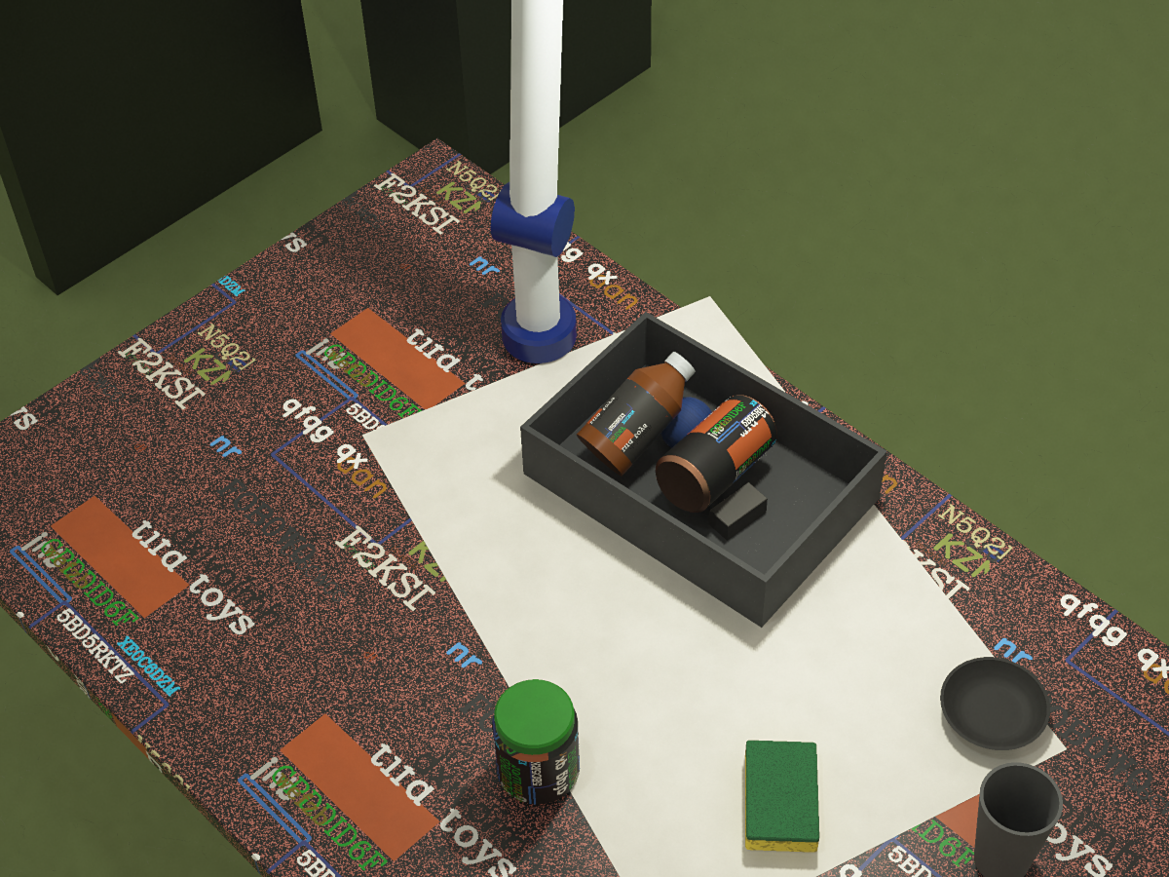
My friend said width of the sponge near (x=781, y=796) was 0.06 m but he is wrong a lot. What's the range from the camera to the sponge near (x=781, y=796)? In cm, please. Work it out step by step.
Actual size ≈ 6.3 cm
Endpoints: (745, 796), (817, 796)
Size in the image = 817 − 745 = 72 px
Focal length ≈ 1880 px
Distance = focal length × actual size ÷ size in the image = 1880 × 6.3 ÷ 72 = 164.5 cm
